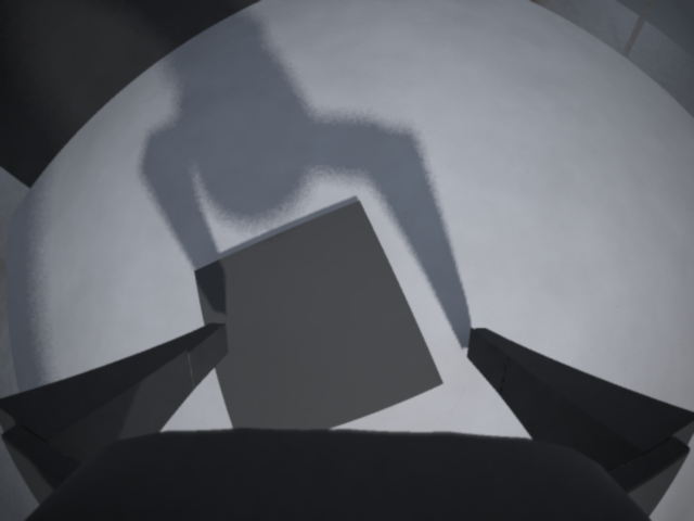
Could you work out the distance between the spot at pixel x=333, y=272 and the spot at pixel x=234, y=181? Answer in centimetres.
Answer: 8.9
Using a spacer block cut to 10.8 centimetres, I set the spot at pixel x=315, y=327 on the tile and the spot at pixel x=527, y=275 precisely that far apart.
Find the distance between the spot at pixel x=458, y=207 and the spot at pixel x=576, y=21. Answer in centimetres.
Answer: 270
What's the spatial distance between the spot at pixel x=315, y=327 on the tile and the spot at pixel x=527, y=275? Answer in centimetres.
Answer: 10.8
